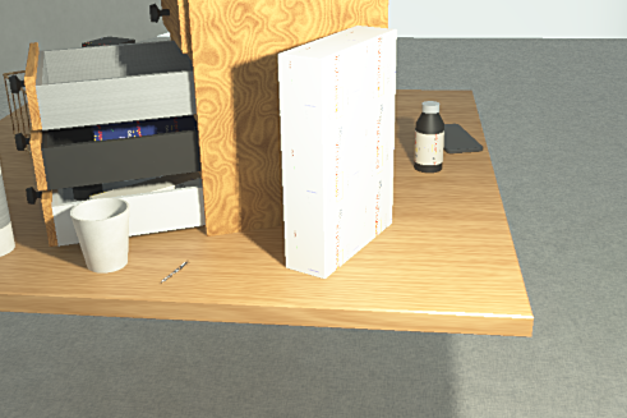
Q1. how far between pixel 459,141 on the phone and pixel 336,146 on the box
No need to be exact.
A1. around 57 centimeters

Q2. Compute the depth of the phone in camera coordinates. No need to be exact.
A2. around 148 centimeters

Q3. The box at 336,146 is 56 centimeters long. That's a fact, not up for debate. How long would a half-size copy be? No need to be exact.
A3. 28 centimeters

